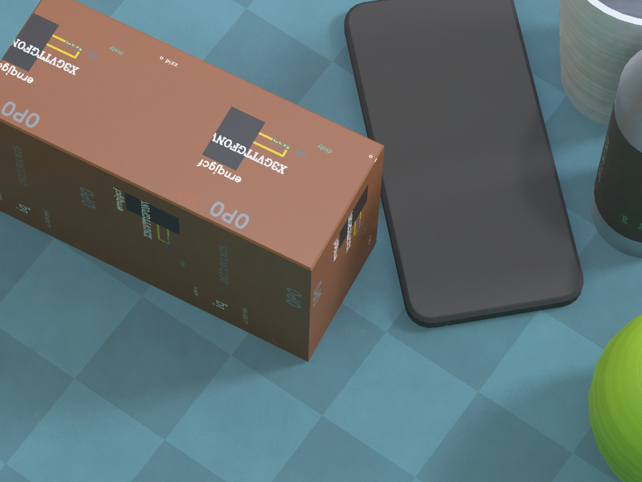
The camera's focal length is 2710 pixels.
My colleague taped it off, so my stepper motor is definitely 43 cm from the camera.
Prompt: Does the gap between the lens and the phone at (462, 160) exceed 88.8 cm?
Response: Yes

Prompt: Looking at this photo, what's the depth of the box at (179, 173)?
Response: Along the camera's viewing axis, the box at (179, 173) is 108.1 cm out.

